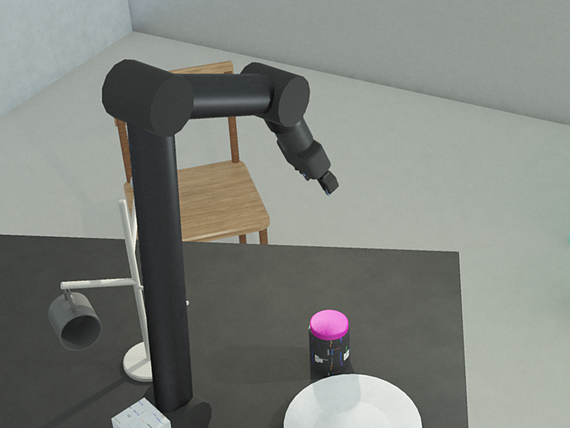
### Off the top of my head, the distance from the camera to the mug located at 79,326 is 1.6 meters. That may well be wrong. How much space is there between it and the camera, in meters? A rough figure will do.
about 1.8 meters

